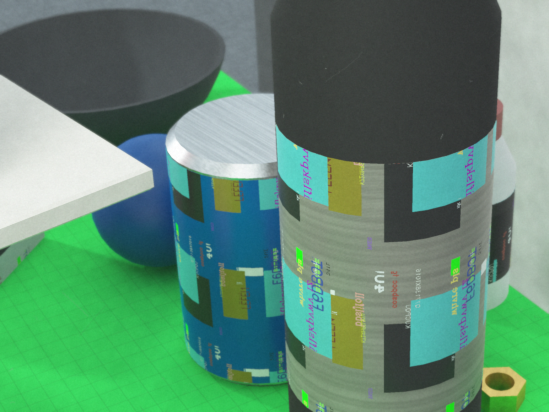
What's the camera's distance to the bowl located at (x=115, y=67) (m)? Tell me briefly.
About 0.789 meters.

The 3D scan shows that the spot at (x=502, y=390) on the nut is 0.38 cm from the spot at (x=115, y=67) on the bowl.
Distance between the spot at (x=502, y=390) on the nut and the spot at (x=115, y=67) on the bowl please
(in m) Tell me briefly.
0.38 cm can't be right. It looks like about 0.38 meters.

